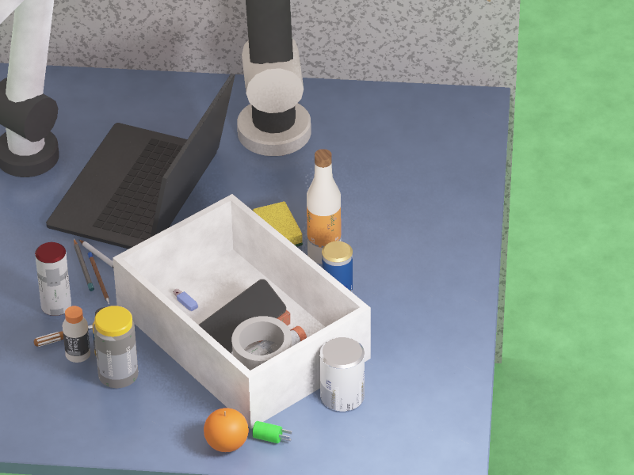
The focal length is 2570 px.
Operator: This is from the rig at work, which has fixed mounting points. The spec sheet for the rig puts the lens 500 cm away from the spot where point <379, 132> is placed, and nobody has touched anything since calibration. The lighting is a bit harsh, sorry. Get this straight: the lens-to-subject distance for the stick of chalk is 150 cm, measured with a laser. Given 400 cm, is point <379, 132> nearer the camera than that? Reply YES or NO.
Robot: NO
